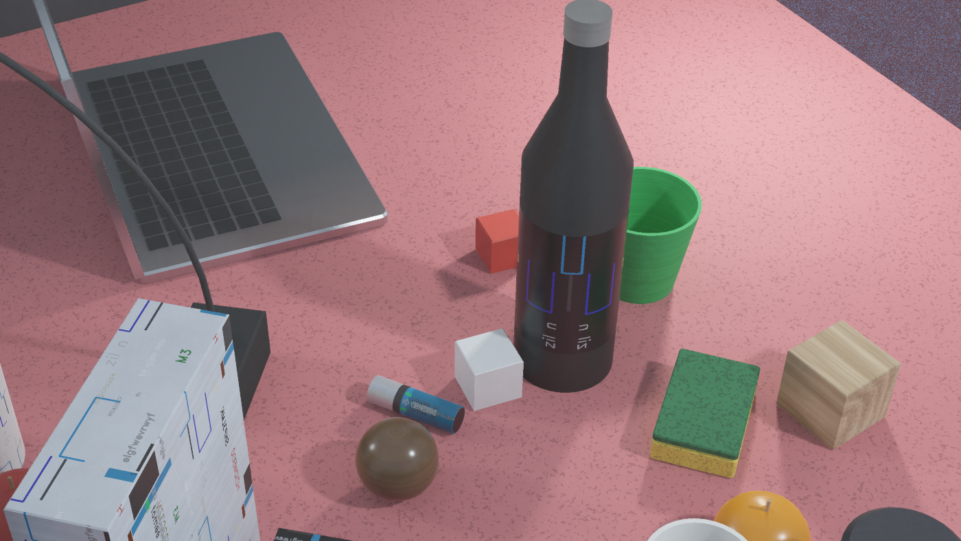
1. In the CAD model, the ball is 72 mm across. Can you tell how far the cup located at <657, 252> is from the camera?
1409 mm
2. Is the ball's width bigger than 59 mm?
yes
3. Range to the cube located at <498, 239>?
1476 mm
